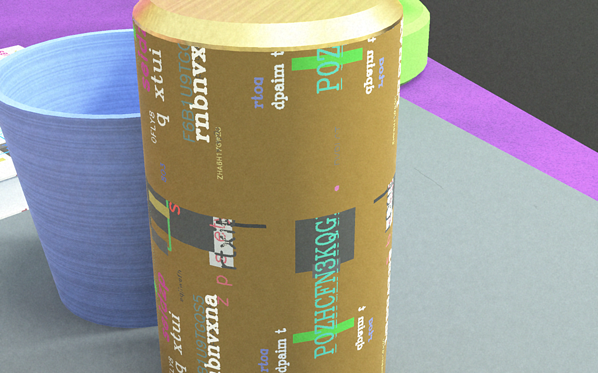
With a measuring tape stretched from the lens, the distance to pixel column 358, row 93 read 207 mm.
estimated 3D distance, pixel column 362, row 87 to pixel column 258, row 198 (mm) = 35
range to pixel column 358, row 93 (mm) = 207
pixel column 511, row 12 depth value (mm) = 919
